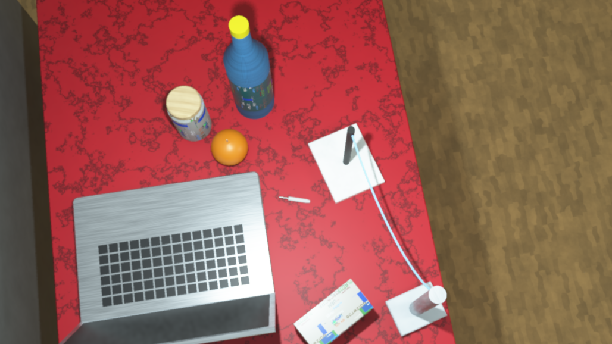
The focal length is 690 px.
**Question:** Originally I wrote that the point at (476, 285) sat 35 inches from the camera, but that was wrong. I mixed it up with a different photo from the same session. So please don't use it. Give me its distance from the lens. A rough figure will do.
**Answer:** 82 inches

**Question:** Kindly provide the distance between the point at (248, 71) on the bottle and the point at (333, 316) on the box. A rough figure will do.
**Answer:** 17 inches

